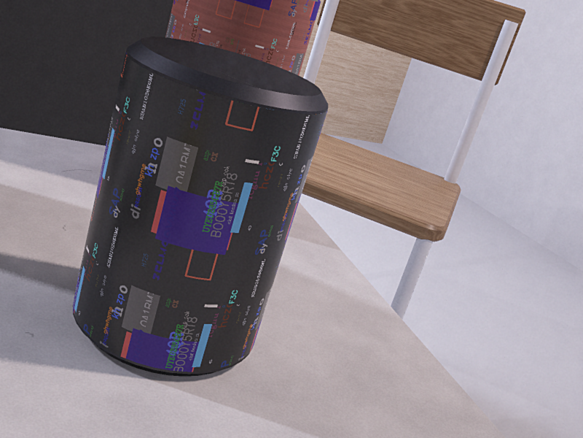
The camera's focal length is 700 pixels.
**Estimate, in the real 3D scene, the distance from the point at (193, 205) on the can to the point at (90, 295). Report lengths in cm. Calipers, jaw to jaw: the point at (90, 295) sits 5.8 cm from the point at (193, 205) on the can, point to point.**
5.8 cm

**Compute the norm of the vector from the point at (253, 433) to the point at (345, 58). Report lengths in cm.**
around 365.7 cm

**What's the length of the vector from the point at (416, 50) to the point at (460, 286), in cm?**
around 102.2 cm

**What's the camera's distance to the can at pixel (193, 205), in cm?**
around 23.1 cm

